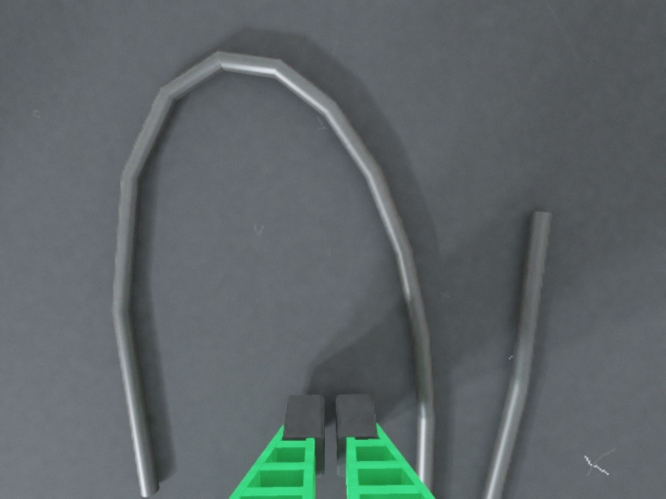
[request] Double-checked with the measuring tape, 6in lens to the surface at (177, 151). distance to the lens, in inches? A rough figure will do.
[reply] 6in
